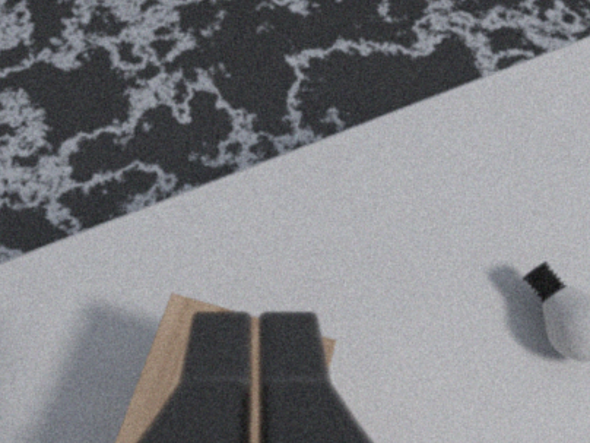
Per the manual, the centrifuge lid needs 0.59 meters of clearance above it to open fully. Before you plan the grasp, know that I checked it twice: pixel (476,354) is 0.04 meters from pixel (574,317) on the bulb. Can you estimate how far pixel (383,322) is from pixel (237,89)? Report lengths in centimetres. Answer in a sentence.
Measured in 3D, the distance from pixel (237,89) to pixel (383,322) is 123.3 centimetres.
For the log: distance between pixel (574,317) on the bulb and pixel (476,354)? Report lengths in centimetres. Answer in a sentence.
Measured point to point, pixel (574,317) on the bulb and pixel (476,354) are 4 centimetres apart.
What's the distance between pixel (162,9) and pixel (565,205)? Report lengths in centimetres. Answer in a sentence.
The vector from pixel (162,9) to pixel (565,205) has a length of 140.1 centimetres.
